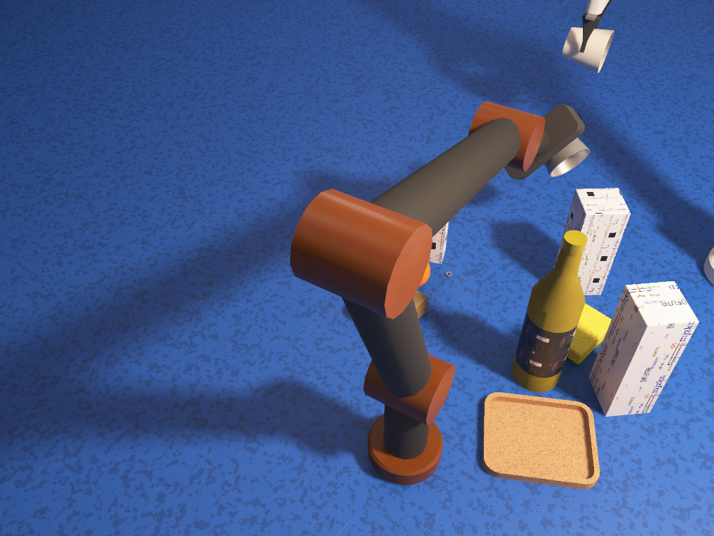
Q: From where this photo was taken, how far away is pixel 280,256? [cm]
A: 128.6
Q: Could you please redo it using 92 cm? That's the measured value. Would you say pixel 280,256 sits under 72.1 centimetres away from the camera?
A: no
